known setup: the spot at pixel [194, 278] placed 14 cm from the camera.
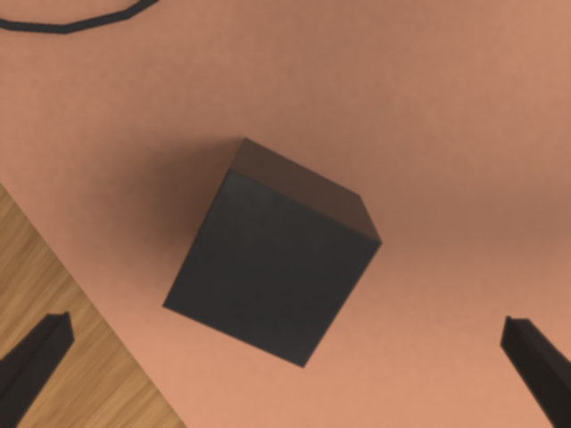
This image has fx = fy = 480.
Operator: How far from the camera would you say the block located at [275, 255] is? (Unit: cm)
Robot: around 13.7 cm
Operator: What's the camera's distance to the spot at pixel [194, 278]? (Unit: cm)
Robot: 14 cm
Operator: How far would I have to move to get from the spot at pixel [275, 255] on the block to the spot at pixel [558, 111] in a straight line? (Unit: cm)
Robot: around 11.7 cm
